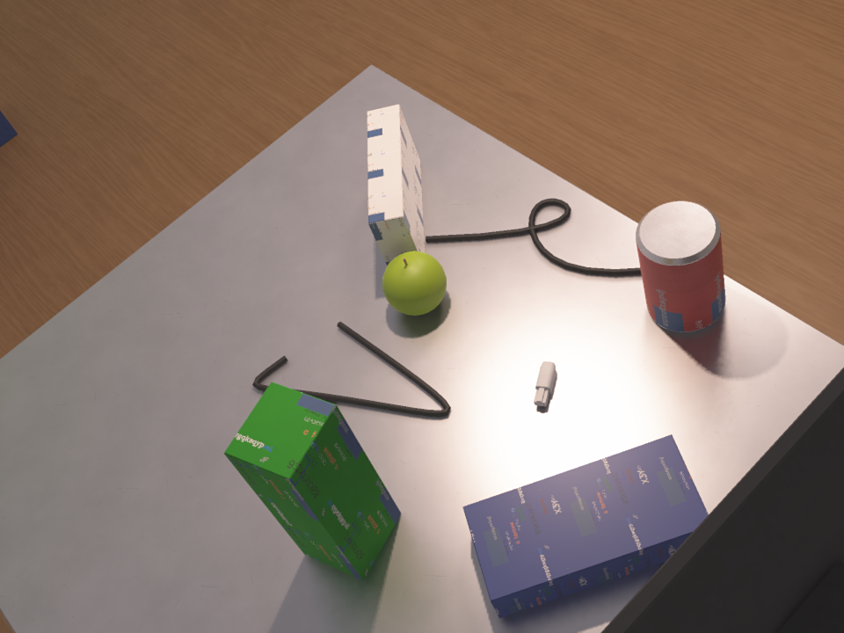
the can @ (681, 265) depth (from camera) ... 38.2 inches
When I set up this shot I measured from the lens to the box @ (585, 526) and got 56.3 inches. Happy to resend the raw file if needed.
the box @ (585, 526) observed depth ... 56.3 inches
